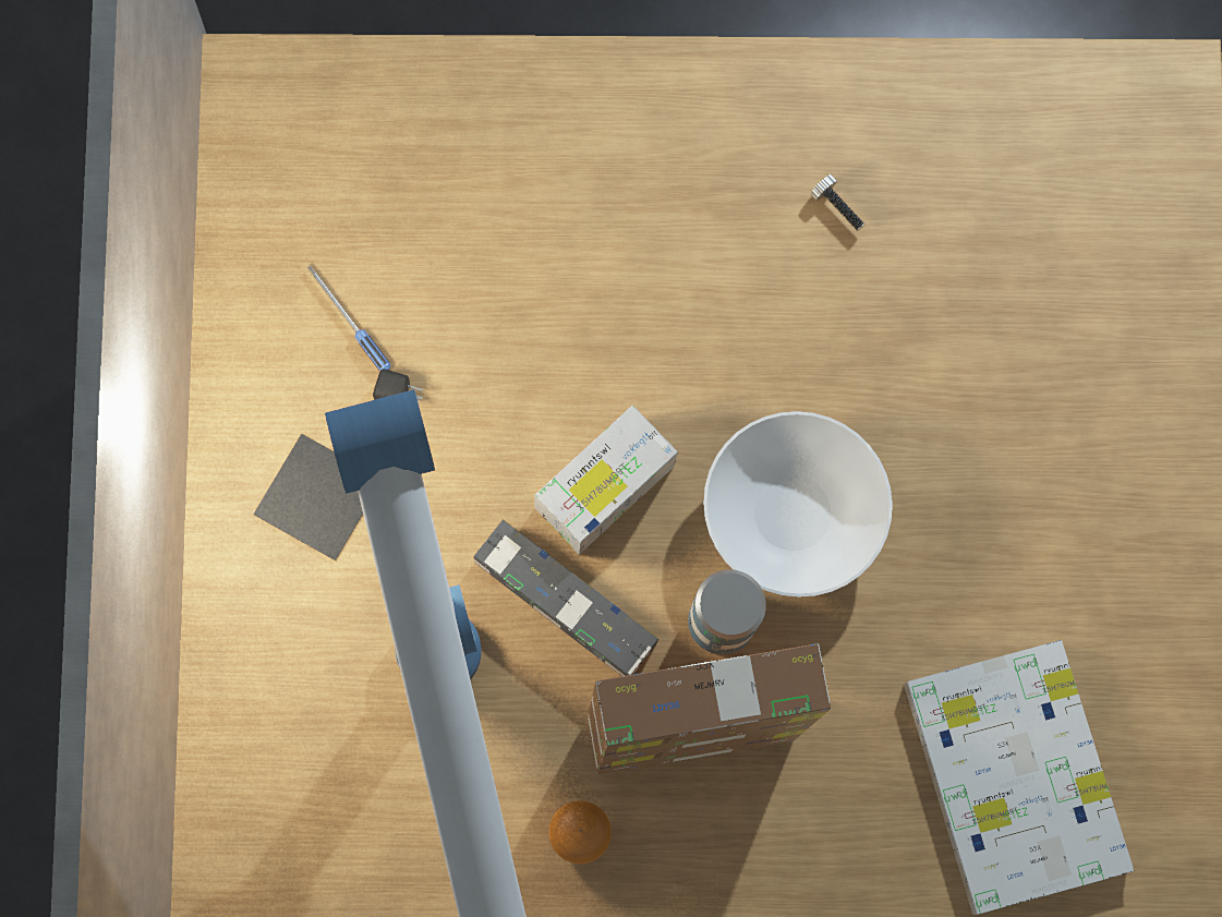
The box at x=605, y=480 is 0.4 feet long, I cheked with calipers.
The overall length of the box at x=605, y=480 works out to 0.4 feet.
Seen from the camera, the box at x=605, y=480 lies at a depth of 7 feet.
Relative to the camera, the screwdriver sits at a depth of 7.2 feet.
